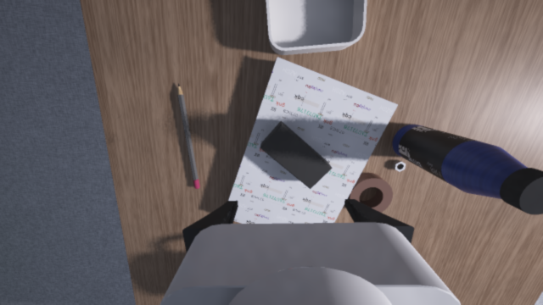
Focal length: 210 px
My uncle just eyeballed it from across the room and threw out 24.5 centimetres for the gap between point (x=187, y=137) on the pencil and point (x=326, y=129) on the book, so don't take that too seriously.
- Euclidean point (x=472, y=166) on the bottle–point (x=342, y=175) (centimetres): 12.5
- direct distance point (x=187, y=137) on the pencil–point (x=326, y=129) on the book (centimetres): 17.8
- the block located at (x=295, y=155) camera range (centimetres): 23.8
